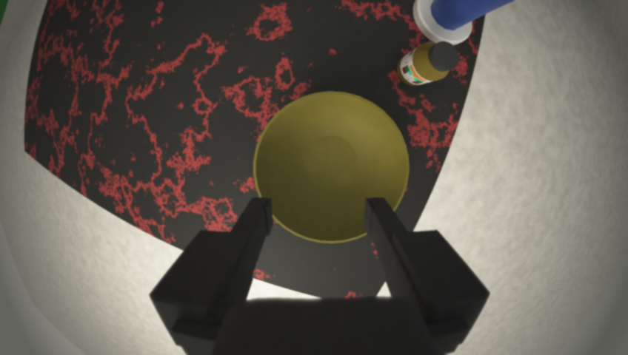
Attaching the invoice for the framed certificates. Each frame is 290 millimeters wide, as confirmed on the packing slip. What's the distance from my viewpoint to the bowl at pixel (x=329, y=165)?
322 millimeters
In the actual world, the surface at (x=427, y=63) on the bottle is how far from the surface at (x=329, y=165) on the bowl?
179 millimeters
